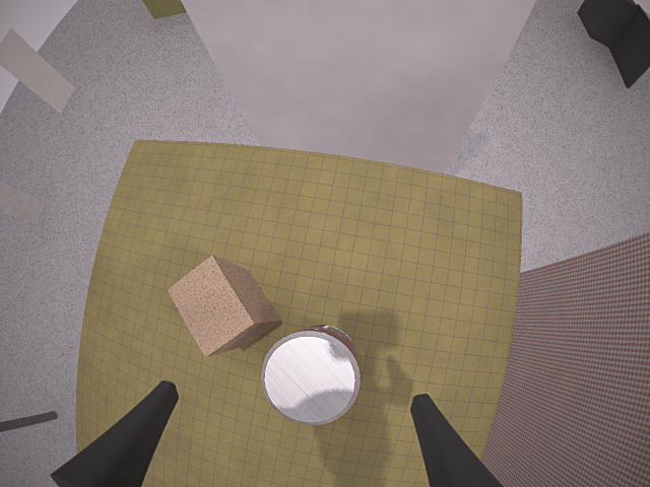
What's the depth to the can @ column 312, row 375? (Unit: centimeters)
~20.6 centimeters.

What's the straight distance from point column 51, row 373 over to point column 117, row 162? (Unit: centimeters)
~142.7 centimeters.

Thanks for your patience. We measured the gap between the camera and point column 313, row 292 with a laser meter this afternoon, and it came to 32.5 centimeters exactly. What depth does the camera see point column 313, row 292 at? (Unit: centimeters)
32.5 centimeters.

